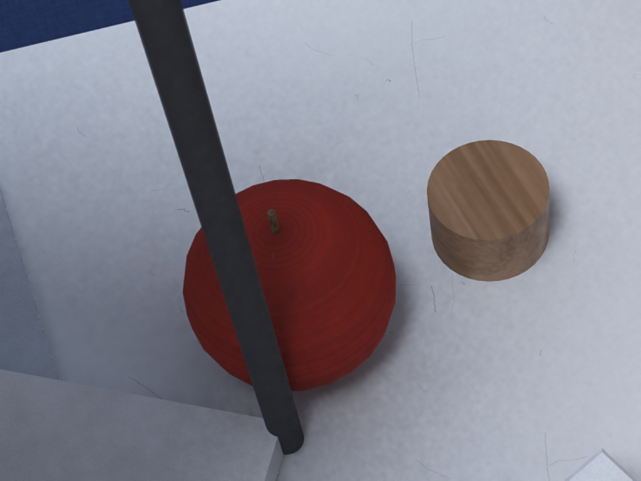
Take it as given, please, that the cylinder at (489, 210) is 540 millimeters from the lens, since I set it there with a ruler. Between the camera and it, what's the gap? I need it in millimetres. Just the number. 540
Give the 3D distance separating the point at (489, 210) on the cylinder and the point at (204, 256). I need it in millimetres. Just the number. 101
